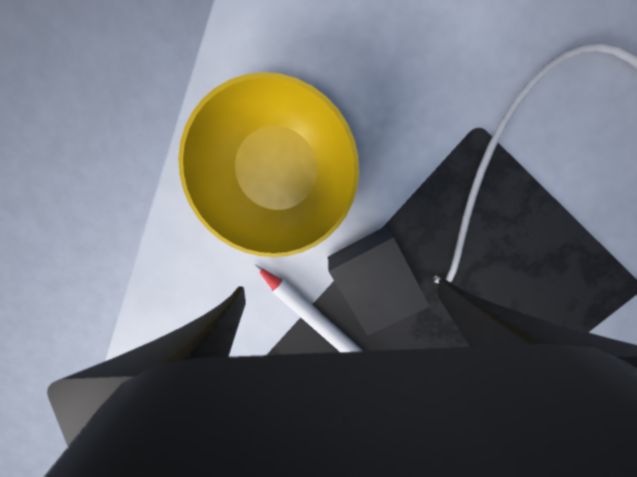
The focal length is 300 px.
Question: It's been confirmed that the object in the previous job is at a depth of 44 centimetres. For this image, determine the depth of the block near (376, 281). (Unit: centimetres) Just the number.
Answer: 21.8

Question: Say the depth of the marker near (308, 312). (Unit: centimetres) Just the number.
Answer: 24.6

